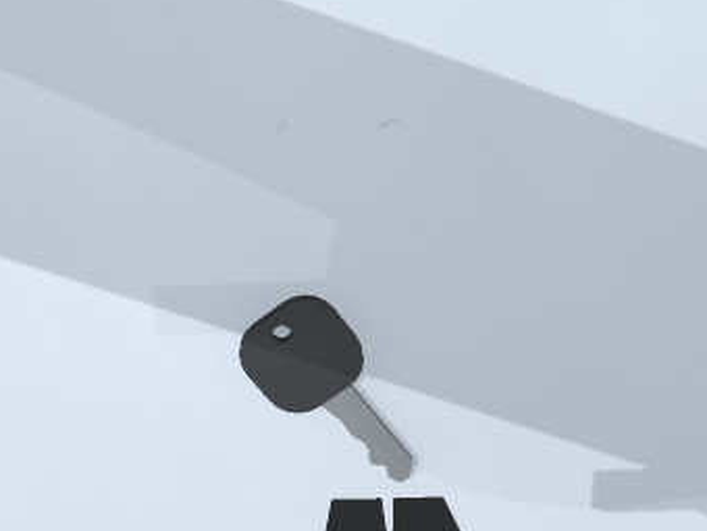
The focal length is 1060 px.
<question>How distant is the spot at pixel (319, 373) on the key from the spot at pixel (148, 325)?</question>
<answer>3.8 centimeters.</answer>
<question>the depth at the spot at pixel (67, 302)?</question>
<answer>21.8 centimeters.</answer>
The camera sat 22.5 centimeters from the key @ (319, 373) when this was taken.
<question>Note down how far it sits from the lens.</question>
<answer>22.5 centimeters.</answer>
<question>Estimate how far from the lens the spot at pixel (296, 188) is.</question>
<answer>21.4 centimeters.</answer>
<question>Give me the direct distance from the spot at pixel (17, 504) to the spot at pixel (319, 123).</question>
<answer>11 centimeters.</answer>
